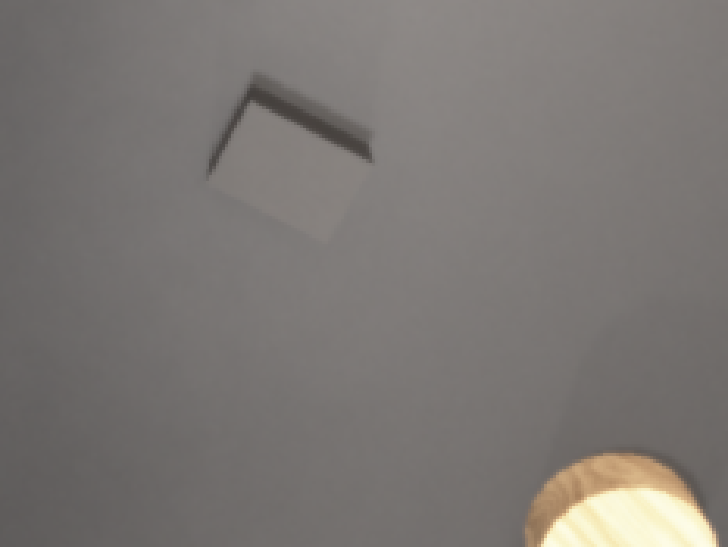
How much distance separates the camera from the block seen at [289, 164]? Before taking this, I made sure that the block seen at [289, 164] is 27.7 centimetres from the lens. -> 27.7 centimetres
